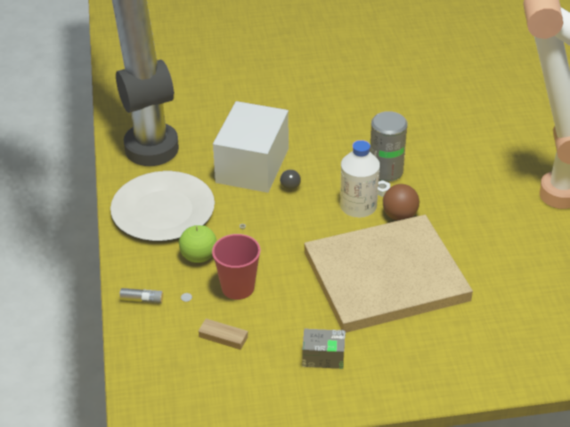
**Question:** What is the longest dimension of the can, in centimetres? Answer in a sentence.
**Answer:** The longest visible dimension of the can is 13 cm.

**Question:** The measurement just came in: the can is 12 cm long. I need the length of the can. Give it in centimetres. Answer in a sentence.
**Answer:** The longest visible dimension of the can is 12 cm.

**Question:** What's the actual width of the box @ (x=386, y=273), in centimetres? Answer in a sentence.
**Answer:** The physical width of the box @ (x=386, y=273) comes out to 21 cm.

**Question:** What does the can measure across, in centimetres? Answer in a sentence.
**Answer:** In reality, the can is 6 cm wide.

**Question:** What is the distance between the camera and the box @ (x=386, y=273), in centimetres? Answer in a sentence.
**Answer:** The camera sees the box @ (x=386, y=273) at a depth of 172 cm.

